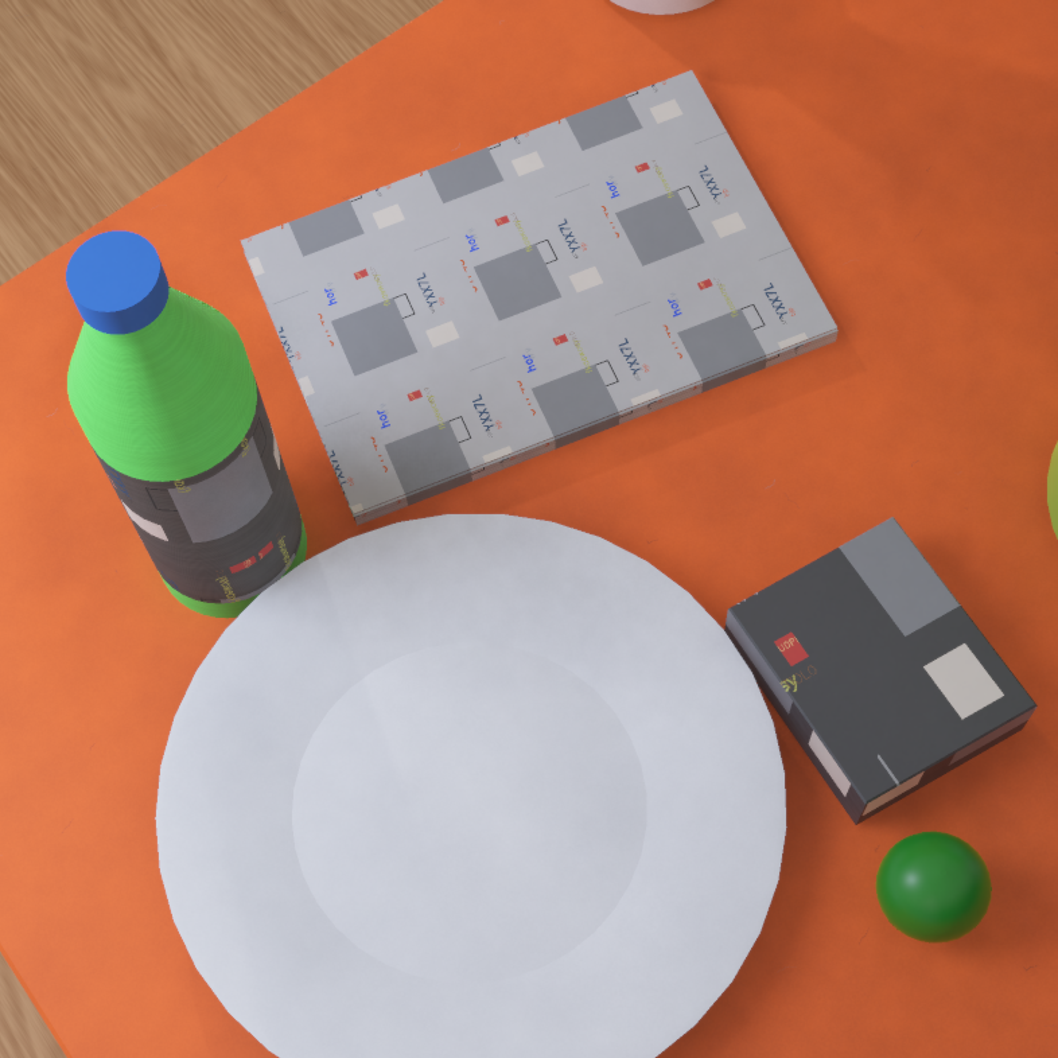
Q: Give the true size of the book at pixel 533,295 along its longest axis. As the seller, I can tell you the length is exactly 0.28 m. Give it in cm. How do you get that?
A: Actual size ≈ 28.0 cm (from the question)
There's nothing to calculate: the length is 28.0 cm.
